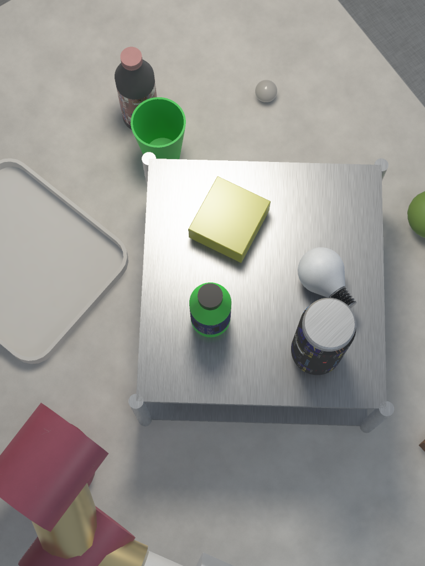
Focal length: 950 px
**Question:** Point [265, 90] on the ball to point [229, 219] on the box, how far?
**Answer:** 325 millimeters

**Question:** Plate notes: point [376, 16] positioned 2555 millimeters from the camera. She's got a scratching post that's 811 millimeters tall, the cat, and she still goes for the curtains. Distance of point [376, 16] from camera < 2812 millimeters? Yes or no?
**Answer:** yes

